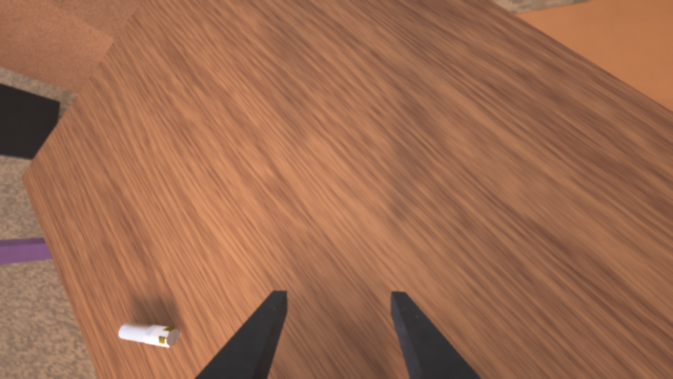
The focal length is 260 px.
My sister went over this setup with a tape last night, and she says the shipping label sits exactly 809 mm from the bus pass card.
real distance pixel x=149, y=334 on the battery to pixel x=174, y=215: 77 mm
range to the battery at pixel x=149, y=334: 167 mm
